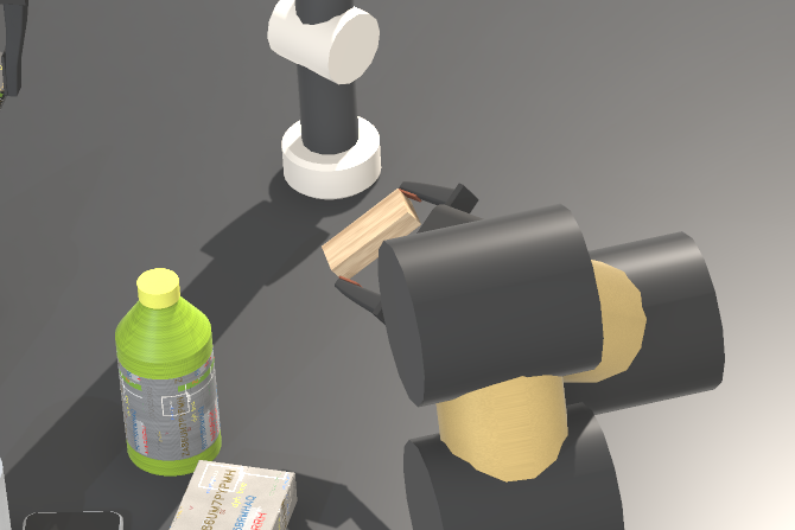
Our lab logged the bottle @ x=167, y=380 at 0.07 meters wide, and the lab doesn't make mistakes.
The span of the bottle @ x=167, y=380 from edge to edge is 0.07 meters.
